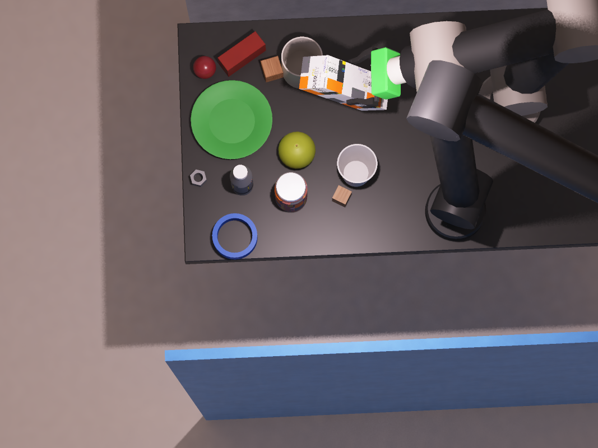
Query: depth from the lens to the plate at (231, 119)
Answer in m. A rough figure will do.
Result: Looks like 3.7 metres.
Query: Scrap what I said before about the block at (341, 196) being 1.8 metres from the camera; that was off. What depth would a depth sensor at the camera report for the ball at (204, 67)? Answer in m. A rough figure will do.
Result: It's about 3.7 metres away.
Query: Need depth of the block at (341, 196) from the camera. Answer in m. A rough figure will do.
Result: 3.6 metres or so.
